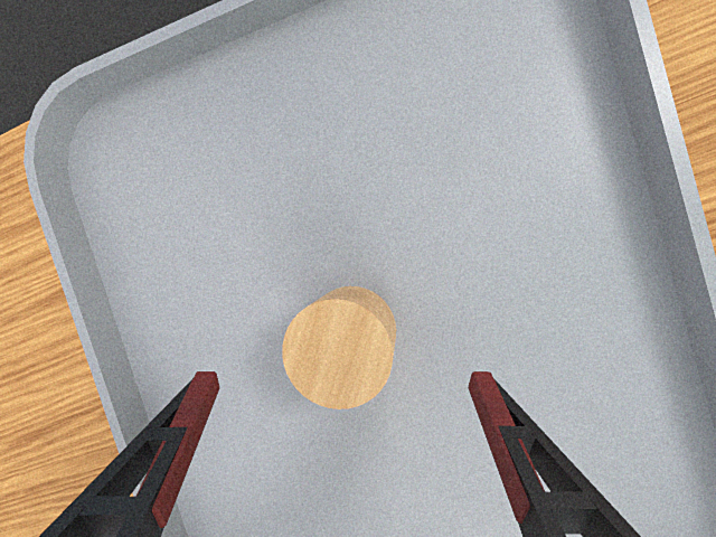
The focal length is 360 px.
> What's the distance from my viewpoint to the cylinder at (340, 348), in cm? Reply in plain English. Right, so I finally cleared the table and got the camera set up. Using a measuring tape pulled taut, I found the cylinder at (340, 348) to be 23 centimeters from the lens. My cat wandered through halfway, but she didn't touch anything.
You said it's 23 cm.
